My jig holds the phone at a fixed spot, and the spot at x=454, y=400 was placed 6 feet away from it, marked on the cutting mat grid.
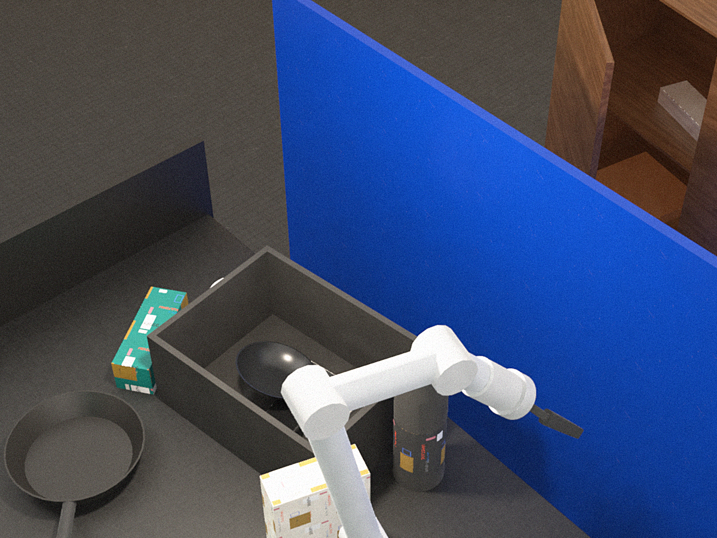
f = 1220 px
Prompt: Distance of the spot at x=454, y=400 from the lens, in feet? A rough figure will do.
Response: I'll go with the given 6 feet.

